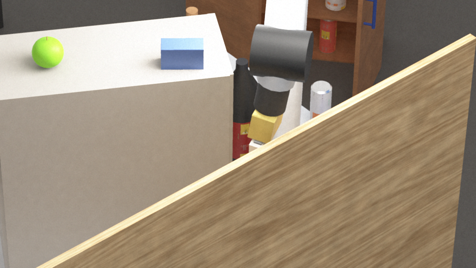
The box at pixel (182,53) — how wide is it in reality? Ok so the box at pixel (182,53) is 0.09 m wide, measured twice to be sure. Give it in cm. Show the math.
True span ~ 9.0 cm (given)
No estimate is needed, so the answer is 9.0 cm.
